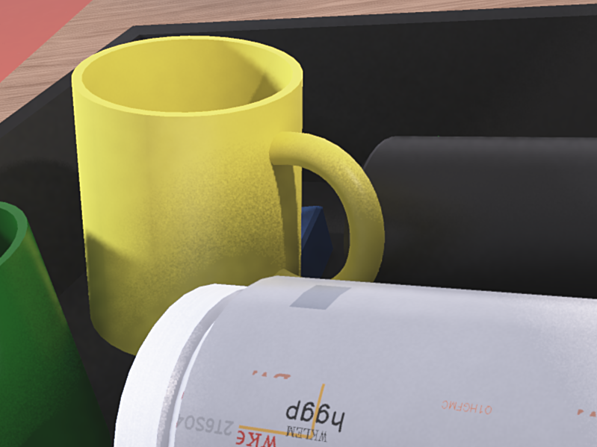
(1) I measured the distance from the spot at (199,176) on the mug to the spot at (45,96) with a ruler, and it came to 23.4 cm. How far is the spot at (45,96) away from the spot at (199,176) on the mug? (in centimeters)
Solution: 23.4 cm
